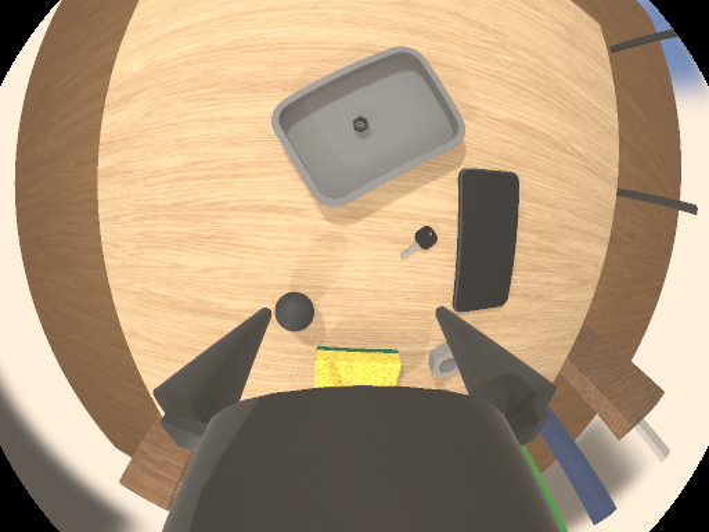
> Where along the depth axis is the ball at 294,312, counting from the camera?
218 millimetres
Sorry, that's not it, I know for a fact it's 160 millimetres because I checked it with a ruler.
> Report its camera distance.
160 millimetres
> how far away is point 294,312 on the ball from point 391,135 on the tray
136 millimetres
